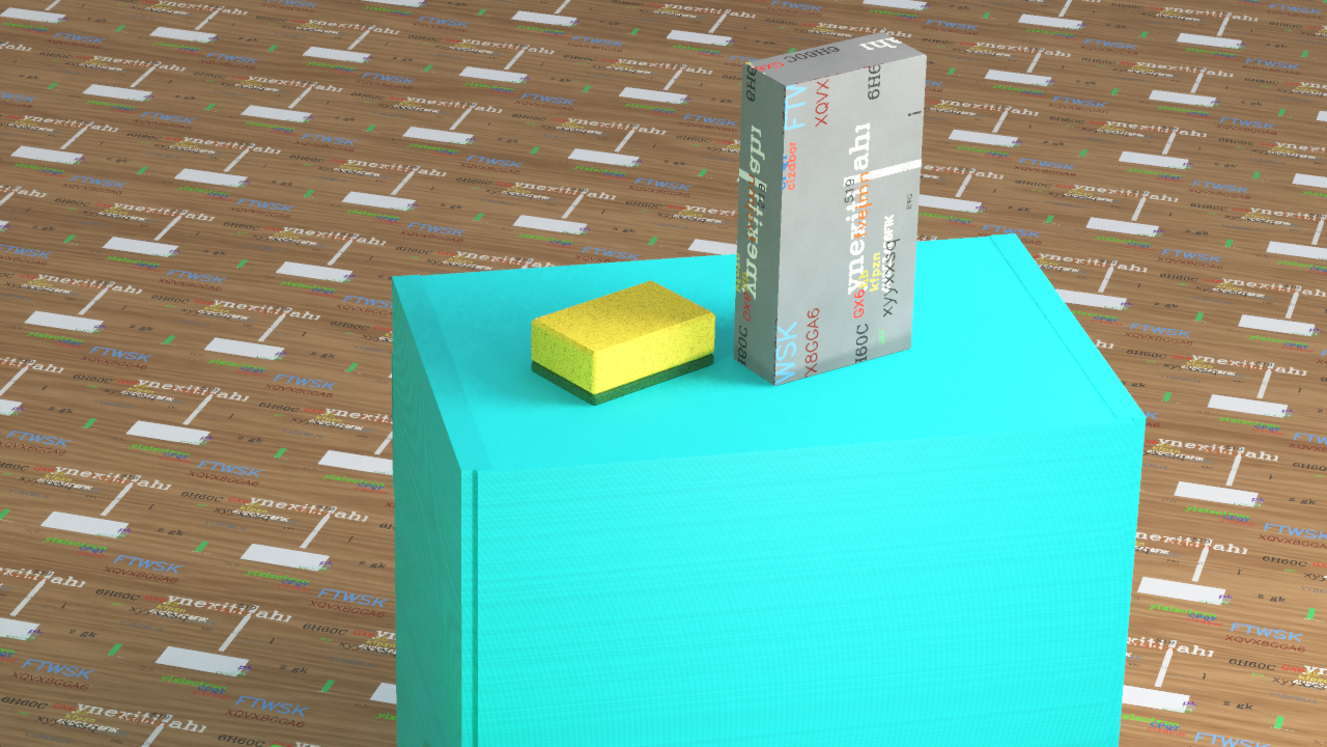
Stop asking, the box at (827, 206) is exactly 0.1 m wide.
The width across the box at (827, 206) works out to 0.1 m.
